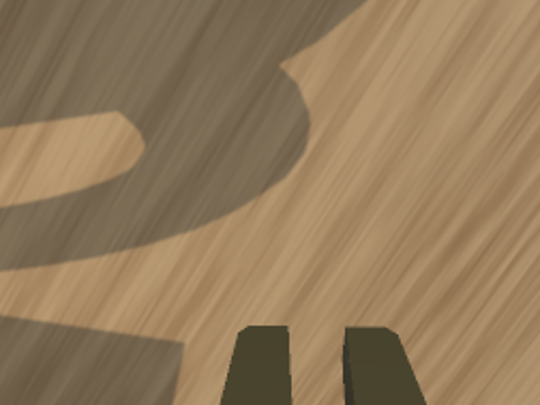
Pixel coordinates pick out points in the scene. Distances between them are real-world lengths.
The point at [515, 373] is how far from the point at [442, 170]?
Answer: around 1.6 inches
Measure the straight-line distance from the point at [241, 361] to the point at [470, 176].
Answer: around 2.5 inches
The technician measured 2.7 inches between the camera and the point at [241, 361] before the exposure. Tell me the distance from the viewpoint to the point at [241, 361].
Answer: 2.7 inches
